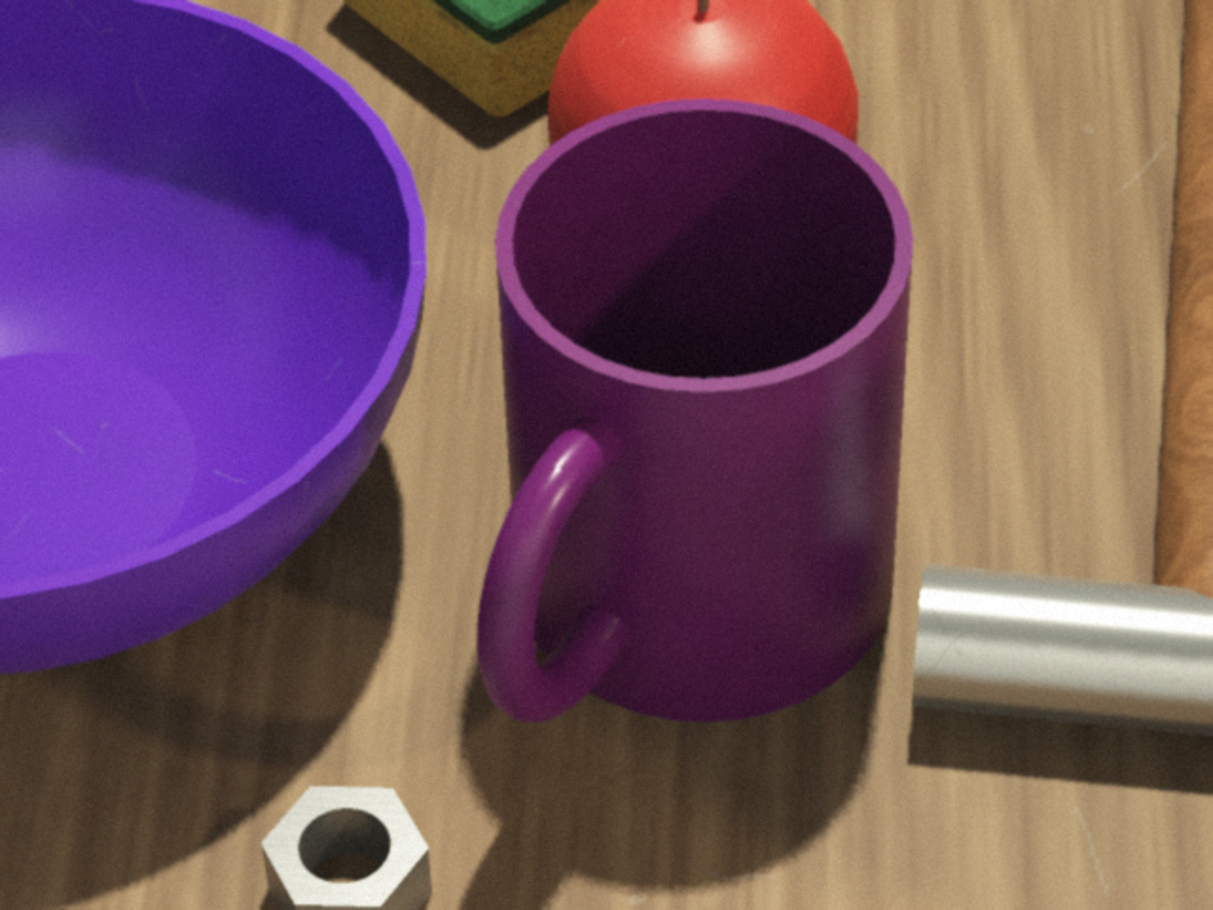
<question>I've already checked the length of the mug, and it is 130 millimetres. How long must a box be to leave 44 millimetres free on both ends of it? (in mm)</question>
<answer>That would be 218 millimetres.</answer>
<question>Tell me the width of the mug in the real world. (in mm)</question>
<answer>80 millimetres</answer>
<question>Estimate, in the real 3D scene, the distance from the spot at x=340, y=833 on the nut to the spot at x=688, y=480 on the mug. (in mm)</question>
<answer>It comes to 105 millimetres.</answer>
